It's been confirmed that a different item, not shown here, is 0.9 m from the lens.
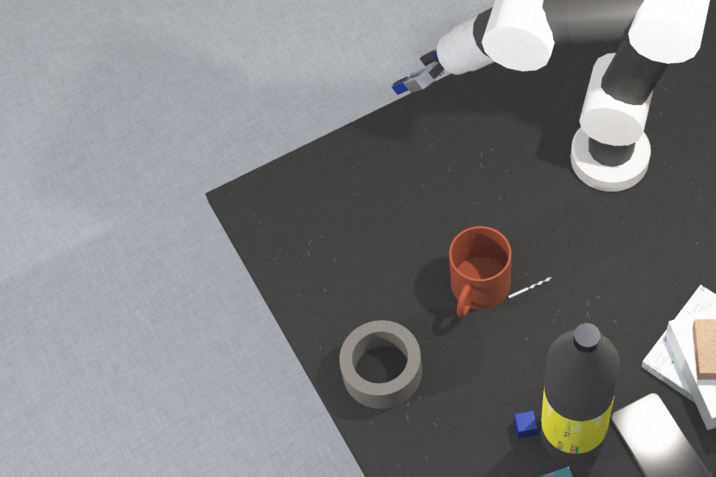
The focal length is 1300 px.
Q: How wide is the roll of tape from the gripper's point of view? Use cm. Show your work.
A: Depth ≈ 174.8 cm
Edges: (342, 374), (420, 354)
Span in the image = √((420 - 342)² + (374 - 354)²) = 81 px
True span = depth · span in the image / focal length = 174.8 · 81 / 1300 = 10.9 cm
